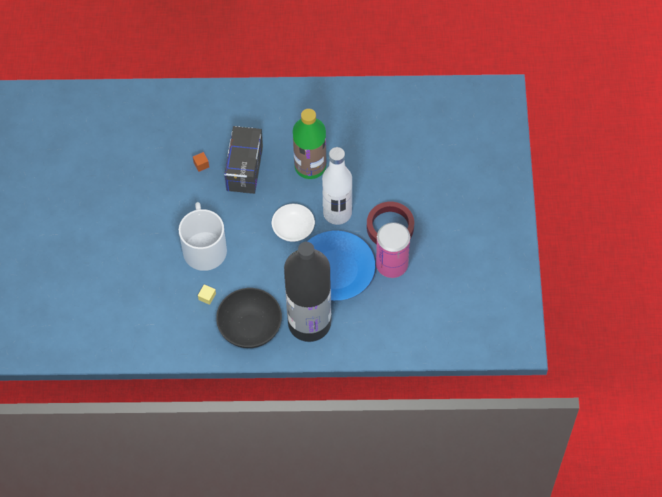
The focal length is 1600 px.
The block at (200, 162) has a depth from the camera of 3.4 metres.
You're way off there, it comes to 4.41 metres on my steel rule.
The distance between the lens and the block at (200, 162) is 4.41 metres.
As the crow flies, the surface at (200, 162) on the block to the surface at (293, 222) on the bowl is 0.31 metres.
